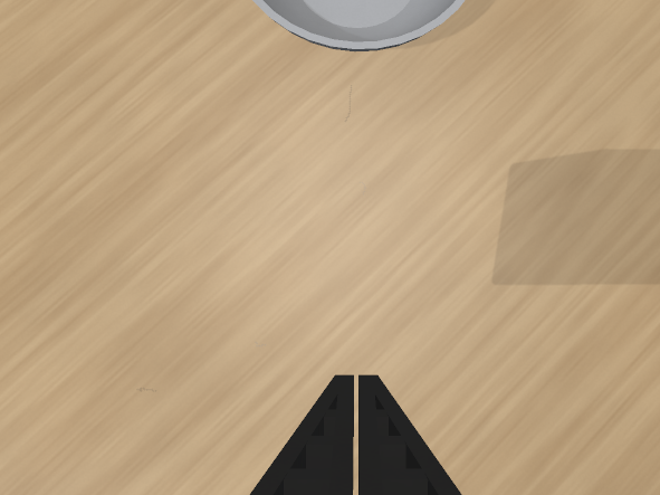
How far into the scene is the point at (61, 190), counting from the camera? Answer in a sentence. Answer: I'd say 293 mm.
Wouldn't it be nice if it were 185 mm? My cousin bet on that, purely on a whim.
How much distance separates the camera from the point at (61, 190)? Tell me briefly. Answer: 293 mm or so.
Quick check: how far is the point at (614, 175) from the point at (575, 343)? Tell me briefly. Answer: Estimated: 72 mm.
